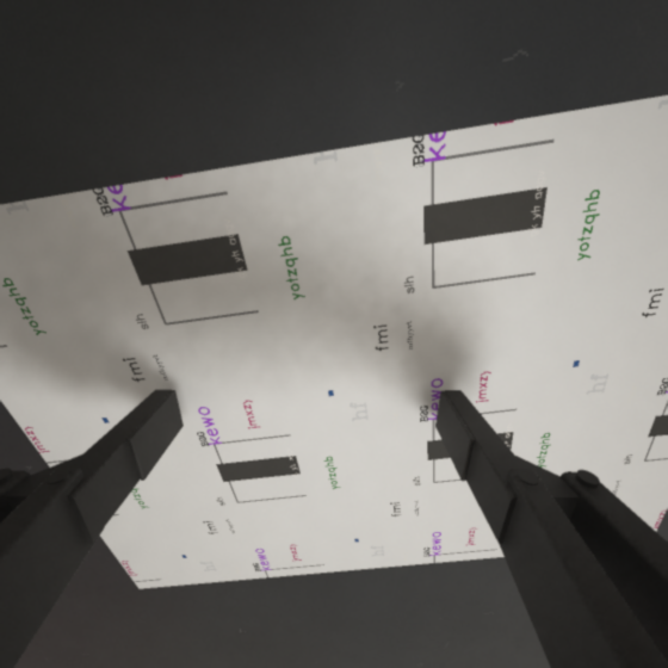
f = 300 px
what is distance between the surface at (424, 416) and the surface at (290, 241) Somewhere around 0.09 m.
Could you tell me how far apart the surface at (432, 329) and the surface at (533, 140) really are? ~0.064 m
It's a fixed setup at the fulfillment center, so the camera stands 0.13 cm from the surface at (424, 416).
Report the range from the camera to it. 0.13 cm can't be right. It looks like about 0.127 m.
